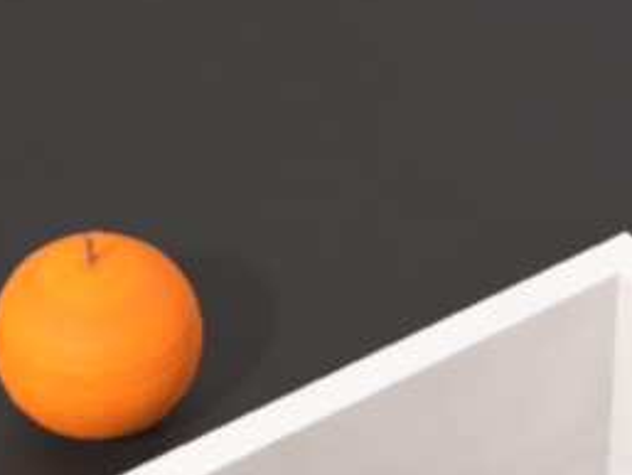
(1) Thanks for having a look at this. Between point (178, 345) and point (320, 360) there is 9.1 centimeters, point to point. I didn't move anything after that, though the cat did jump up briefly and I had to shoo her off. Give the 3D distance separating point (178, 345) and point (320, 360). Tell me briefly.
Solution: Based on your figure, 9.1 centimeters.
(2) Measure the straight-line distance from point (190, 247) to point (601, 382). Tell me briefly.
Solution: I get 37.8 centimeters.
